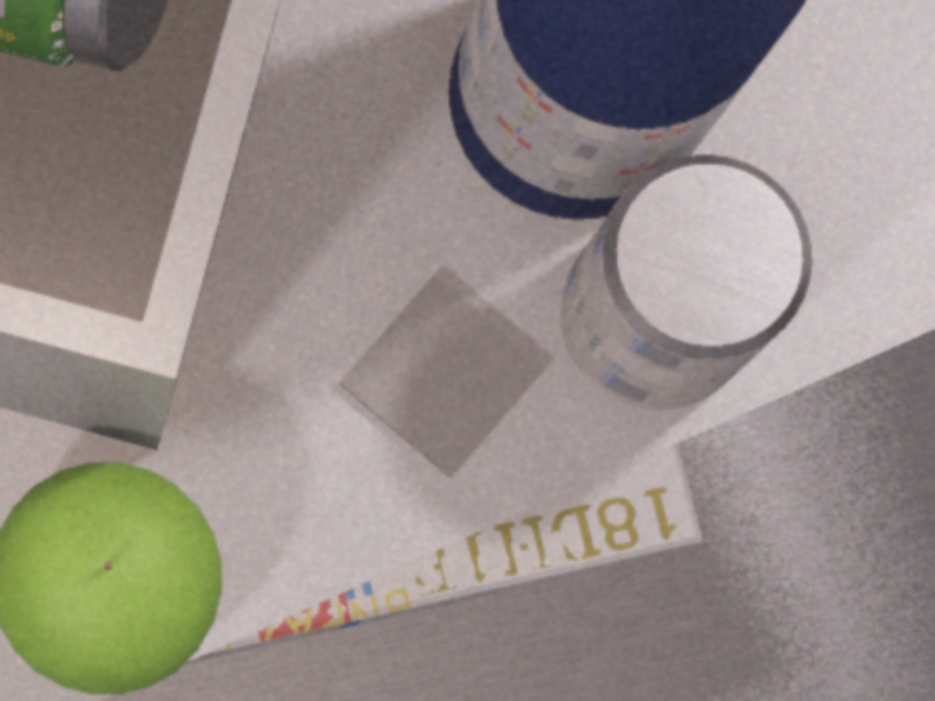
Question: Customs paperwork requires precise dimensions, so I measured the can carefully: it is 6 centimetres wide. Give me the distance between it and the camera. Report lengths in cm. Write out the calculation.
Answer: True size ≈ 6.0 cm (from the question)
Opposite edges: (612, 211), (756, 354)
Apparent size = sqrt((756 - 612)^2 + (354 - 211)^2) = 203 px
Focal length ≈ 4540 px
Depth = focal length * true size / apparent size = 4540 * 6.0 / 203 = 134.2 cm
